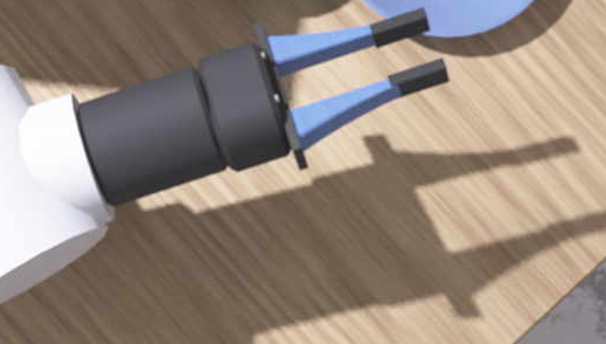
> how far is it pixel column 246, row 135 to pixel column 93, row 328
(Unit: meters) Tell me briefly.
Roughly 0.2 m.
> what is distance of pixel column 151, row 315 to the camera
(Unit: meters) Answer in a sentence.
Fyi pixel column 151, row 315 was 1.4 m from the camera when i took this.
I'll go with the given 1.4 m.
